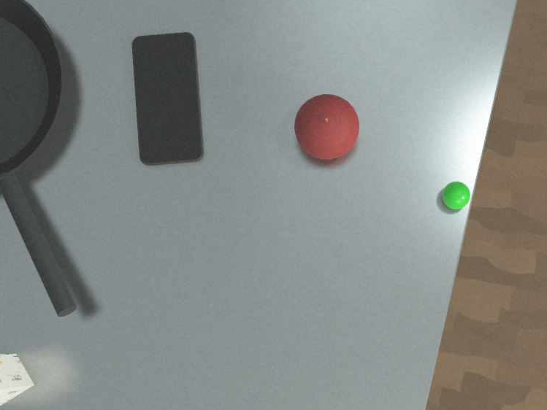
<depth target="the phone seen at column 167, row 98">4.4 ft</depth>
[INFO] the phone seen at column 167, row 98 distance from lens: 4.4 ft.
